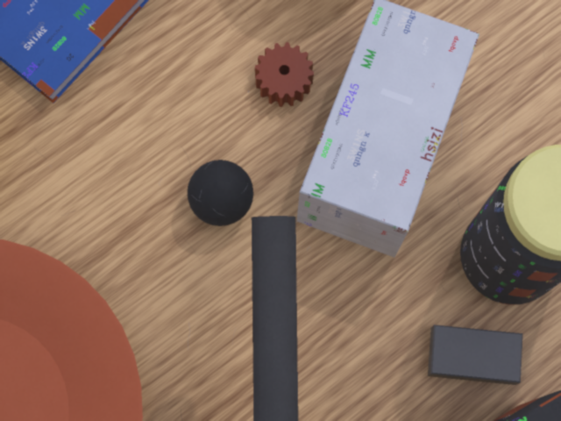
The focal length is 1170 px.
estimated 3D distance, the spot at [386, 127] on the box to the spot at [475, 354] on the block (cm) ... 14
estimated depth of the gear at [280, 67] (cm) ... 72
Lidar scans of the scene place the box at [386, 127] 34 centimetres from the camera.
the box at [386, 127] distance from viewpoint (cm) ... 34
